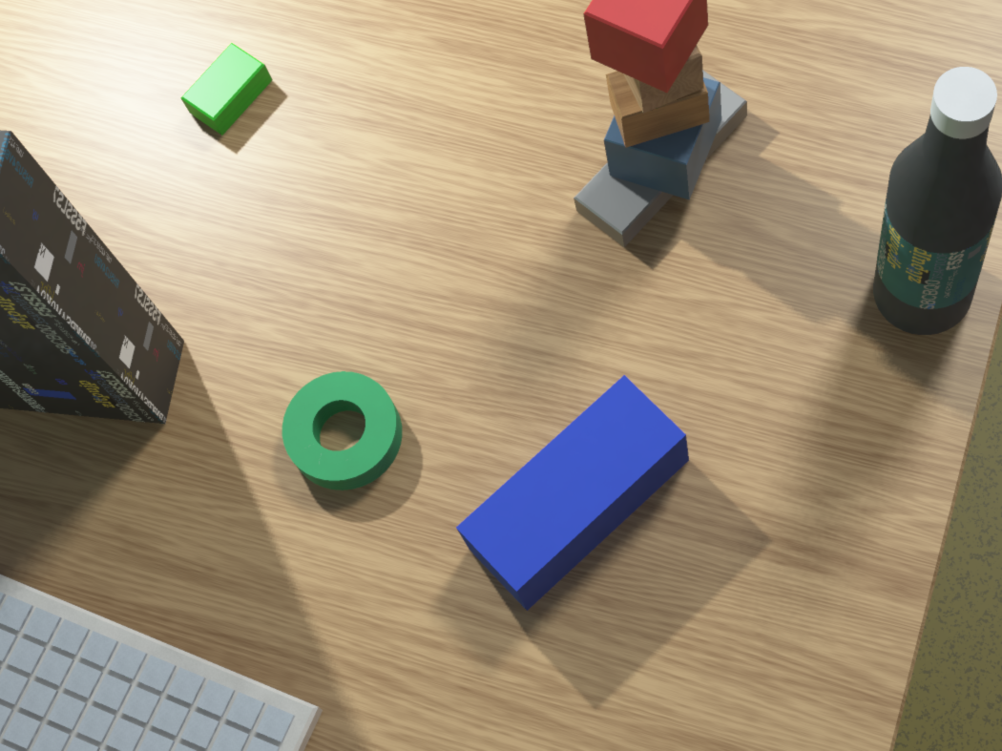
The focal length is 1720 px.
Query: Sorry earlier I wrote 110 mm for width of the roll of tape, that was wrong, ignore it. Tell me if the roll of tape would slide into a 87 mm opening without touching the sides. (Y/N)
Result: Y.
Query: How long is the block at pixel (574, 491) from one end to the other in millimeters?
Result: 131 mm.
